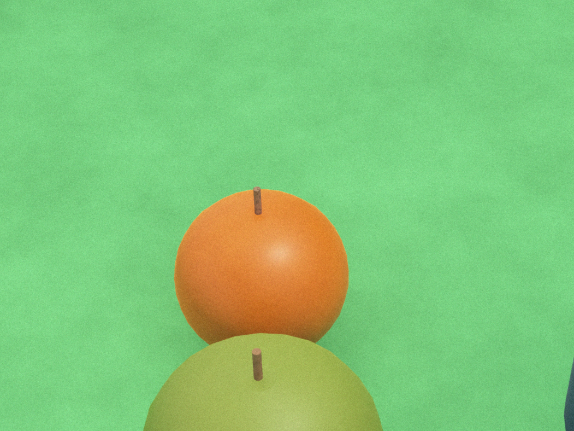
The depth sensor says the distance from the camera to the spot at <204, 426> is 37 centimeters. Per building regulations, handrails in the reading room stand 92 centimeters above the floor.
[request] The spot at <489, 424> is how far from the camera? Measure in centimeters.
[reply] 46.4 cm
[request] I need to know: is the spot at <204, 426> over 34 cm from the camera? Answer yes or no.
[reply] Yes
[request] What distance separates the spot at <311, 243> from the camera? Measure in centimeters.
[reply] 46.1 cm
